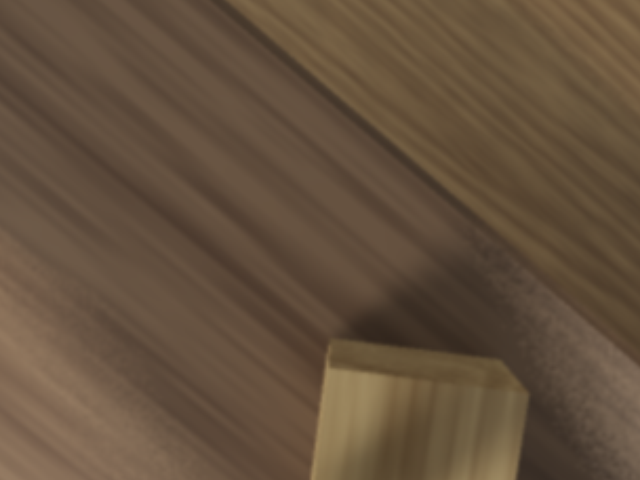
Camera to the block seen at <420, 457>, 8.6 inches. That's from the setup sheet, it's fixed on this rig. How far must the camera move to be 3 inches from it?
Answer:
5.6 inches
